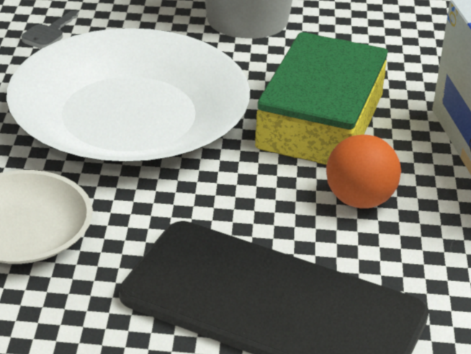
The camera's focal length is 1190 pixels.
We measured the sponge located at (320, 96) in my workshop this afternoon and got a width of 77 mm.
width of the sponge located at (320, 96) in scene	77 mm
